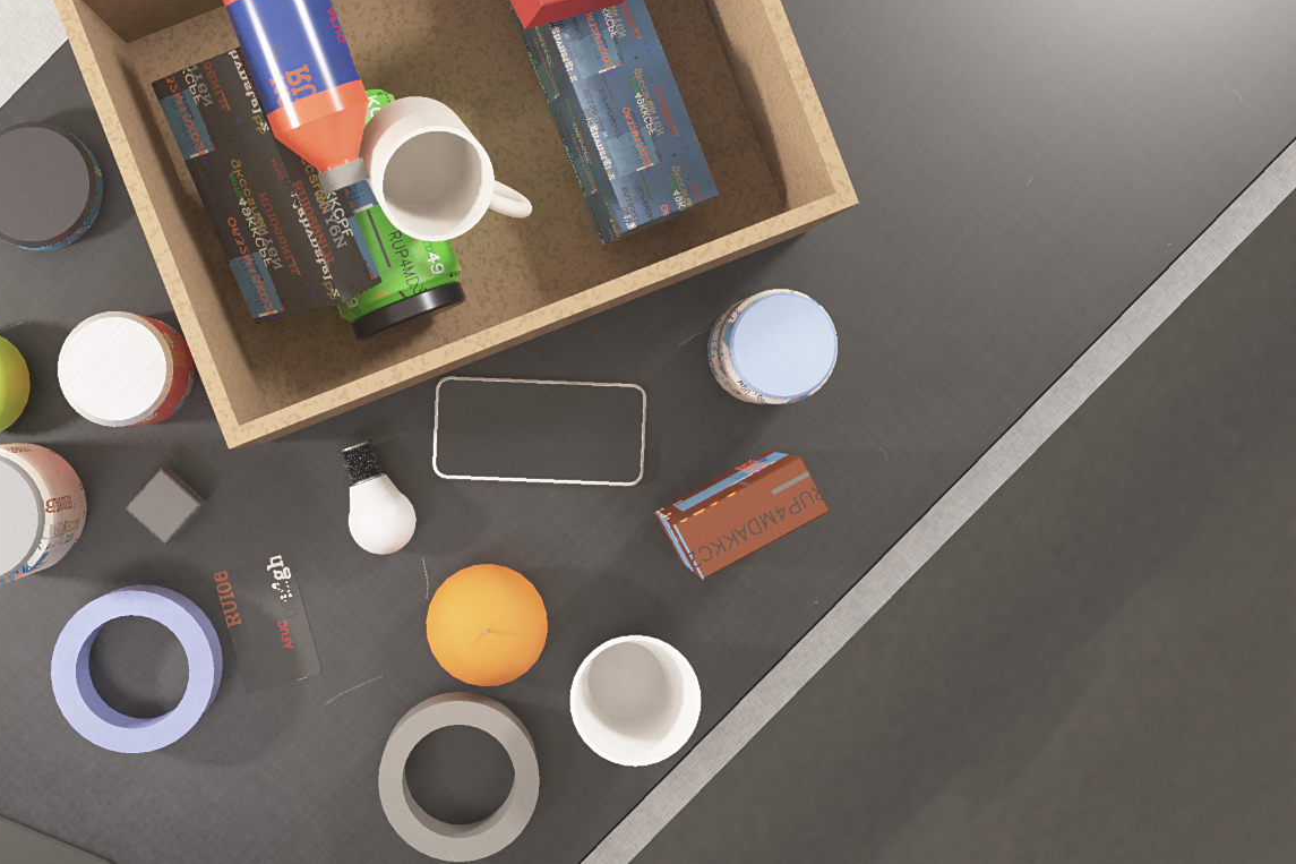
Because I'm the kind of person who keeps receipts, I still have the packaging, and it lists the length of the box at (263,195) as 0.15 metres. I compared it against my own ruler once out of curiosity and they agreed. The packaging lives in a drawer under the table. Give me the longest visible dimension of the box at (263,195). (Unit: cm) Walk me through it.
True size ≈ 15.0 cm (from the question)
There's nothing to calculate: the length is 15.0 cm.
